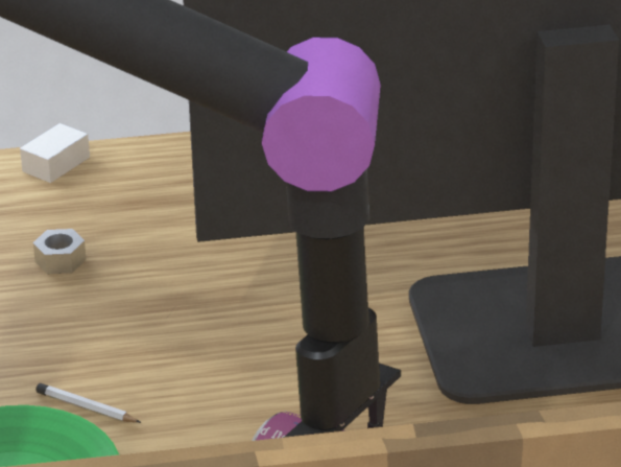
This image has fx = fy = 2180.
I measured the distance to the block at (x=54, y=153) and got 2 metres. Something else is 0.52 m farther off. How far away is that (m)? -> 2.52 m.
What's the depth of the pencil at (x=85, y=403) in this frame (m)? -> 1.71 m.
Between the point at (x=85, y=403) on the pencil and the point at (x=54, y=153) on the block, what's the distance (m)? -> 0.36 m.
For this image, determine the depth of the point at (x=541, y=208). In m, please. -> 1.69 m.
